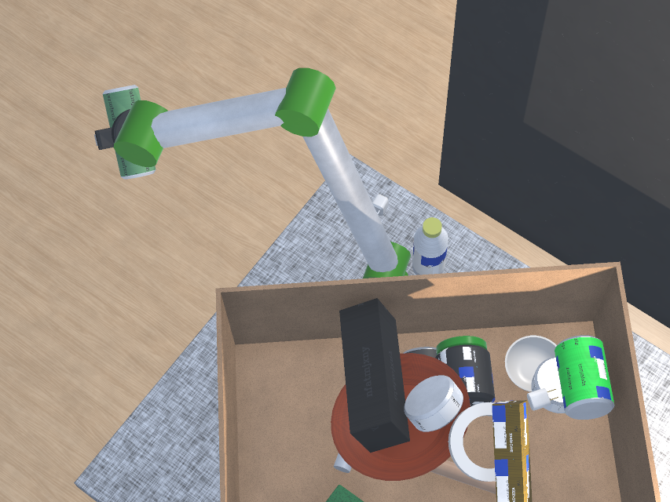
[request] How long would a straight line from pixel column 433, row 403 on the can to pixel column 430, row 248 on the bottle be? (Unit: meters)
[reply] 0.29
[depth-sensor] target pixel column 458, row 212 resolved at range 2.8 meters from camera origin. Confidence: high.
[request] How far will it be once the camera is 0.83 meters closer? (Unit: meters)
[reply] 1.97
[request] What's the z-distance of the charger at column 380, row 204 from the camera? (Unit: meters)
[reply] 2.06
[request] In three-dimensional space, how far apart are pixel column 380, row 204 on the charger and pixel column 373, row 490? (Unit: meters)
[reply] 0.47
